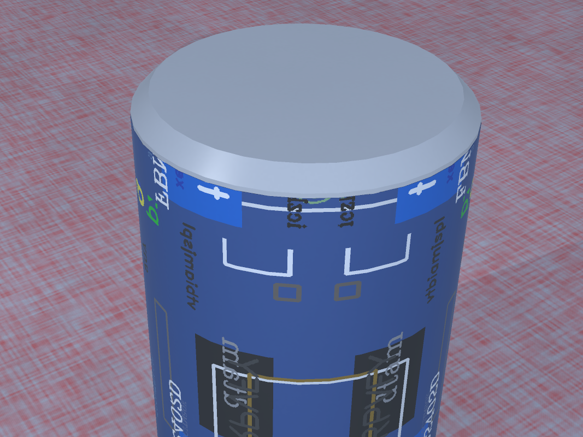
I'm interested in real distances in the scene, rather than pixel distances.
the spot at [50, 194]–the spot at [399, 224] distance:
22 cm
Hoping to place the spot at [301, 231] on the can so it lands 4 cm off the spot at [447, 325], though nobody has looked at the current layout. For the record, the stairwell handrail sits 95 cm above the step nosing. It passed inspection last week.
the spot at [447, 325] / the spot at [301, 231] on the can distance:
6 cm
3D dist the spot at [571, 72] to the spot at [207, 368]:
32 cm
